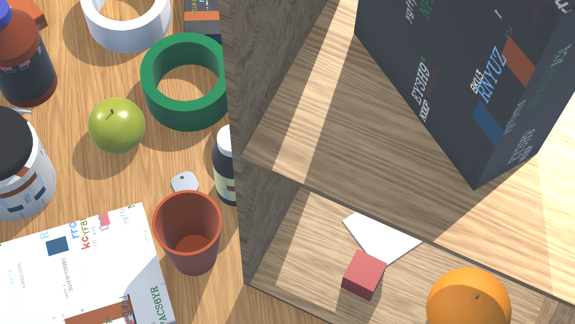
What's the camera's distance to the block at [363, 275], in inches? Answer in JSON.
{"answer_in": 35.8}
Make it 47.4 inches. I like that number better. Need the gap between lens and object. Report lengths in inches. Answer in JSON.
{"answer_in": 35.8}
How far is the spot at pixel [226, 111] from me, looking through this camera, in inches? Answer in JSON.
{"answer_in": 40.5}
